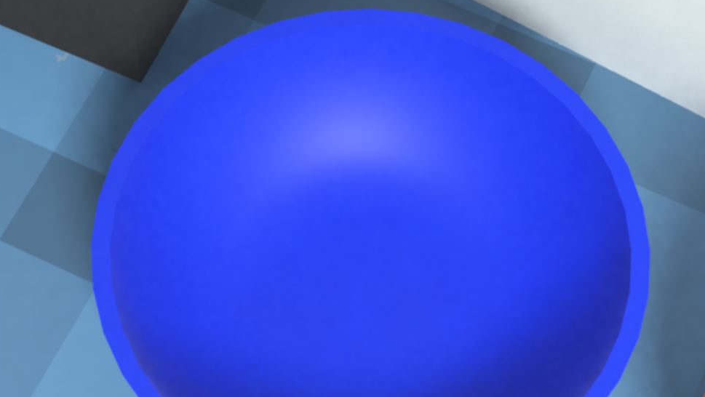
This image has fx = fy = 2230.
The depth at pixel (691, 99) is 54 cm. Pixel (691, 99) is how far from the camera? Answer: 54 cm
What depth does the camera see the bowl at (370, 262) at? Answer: 51.8 cm
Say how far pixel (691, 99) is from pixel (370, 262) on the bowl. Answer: 8.9 cm
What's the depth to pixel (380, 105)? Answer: 52.4 cm
